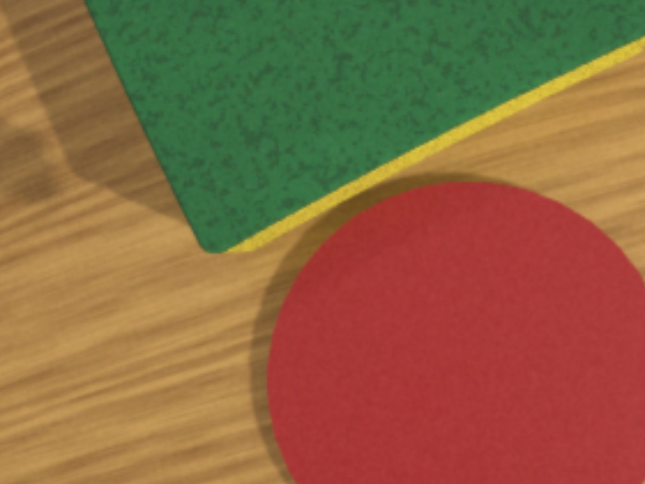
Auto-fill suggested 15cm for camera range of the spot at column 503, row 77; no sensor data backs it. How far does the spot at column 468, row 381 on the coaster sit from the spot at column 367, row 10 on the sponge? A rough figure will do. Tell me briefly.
Close to 9cm.
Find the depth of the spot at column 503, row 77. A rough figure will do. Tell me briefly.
19cm, roughly.
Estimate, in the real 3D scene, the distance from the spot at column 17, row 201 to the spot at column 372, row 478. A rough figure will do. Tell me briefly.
About 12cm apart.
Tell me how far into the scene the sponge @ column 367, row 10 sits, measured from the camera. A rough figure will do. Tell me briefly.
Around 19cm.
